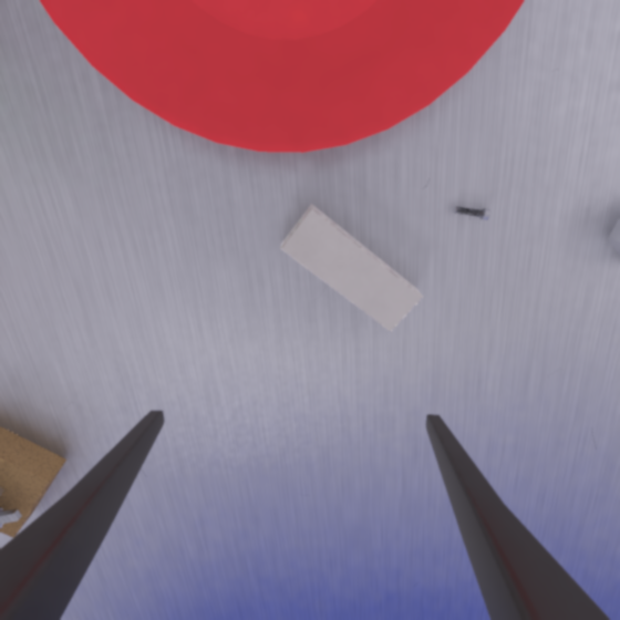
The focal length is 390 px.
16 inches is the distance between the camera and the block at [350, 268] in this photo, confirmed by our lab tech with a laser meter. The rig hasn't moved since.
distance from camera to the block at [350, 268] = 16 inches
